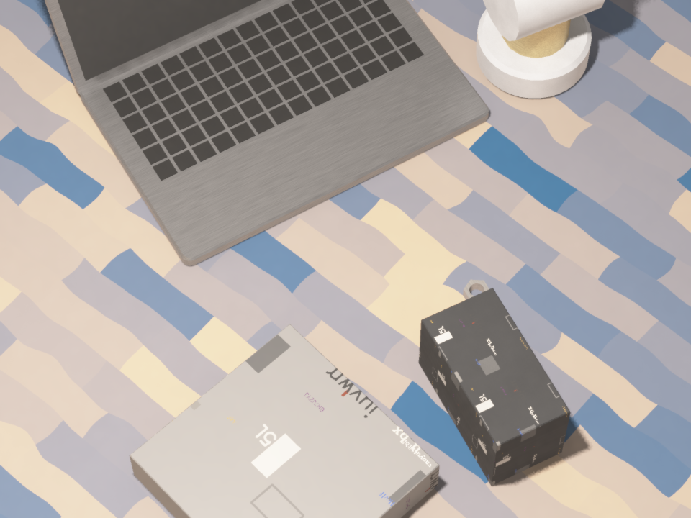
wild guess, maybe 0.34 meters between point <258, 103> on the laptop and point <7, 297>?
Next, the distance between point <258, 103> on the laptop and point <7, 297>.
Around 0.28 meters.
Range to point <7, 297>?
Around 1.61 meters.
